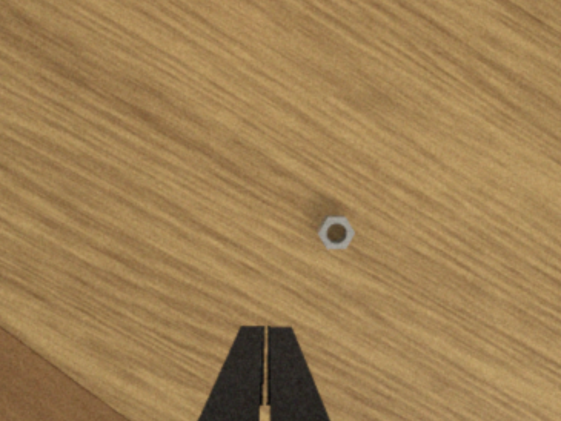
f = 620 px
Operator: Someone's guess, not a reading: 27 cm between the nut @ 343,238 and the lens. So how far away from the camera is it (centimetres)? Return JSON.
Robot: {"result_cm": 25}
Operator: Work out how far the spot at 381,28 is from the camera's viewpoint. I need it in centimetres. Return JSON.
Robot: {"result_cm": 25}
